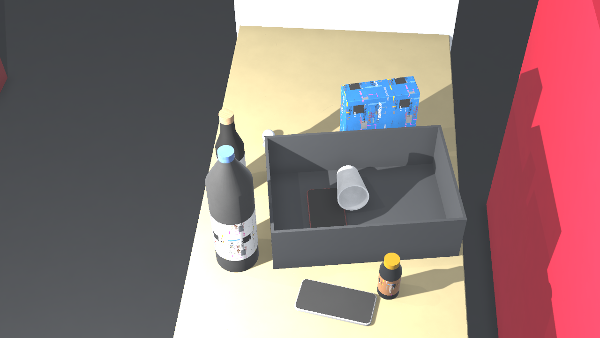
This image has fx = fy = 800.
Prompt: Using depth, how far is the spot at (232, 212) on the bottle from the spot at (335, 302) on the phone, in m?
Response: 0.28

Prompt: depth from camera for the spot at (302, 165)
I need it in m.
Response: 1.79

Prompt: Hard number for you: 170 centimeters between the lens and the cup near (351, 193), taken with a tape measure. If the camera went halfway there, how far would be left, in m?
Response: 0.85

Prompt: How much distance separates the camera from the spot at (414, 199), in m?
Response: 1.7

